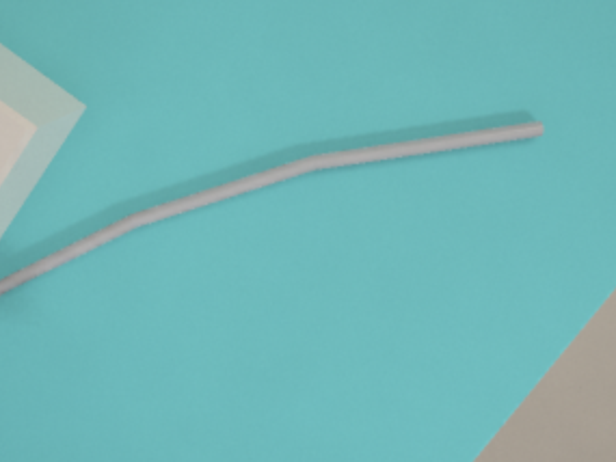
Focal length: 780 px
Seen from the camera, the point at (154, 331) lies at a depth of 8.6 inches.
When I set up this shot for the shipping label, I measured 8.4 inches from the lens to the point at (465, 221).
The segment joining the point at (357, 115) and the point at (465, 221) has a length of 1.6 inches.
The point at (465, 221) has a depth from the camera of 8.4 inches.
